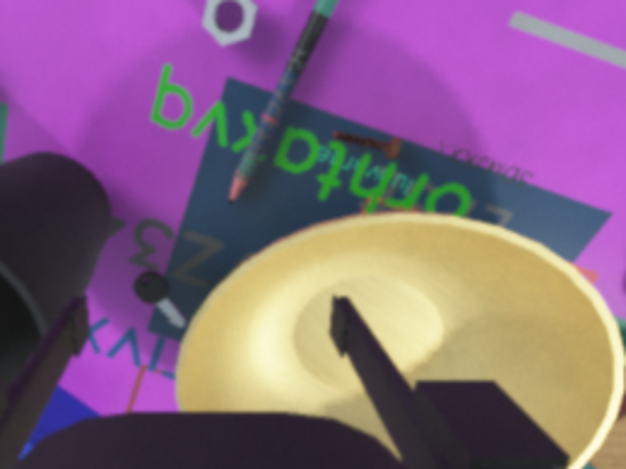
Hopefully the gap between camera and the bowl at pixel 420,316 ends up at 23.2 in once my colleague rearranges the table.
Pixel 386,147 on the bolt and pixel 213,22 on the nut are 3.5 in apart.
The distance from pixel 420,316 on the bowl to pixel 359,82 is 4.8 in.
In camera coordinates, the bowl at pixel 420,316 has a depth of 10.8 in.
